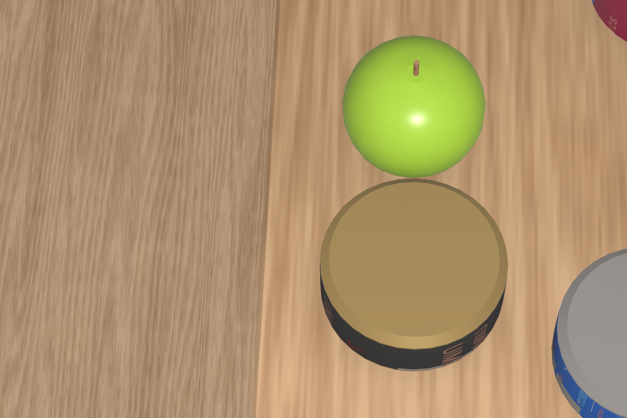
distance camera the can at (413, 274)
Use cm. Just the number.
90.7

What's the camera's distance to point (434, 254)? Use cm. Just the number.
91.1

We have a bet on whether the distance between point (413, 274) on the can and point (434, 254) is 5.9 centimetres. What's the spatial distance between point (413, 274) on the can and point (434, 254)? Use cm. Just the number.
1.4

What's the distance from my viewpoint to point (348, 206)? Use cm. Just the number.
92.4

